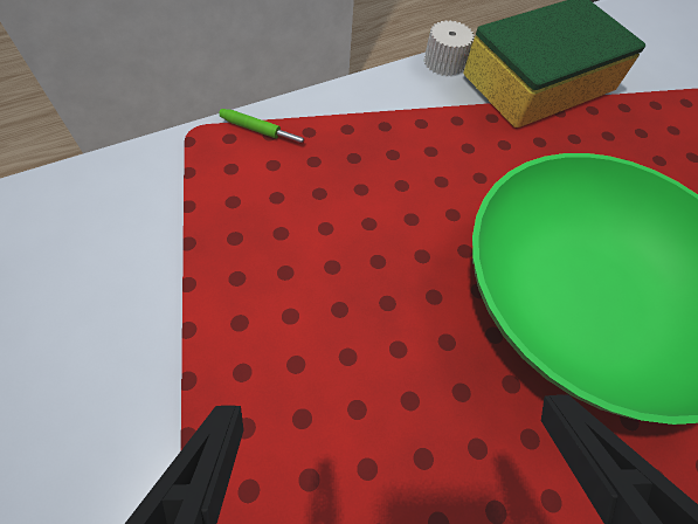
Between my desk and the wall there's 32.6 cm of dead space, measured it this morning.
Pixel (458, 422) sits 21 cm from the camera.
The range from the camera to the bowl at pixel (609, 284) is 24.7 cm.
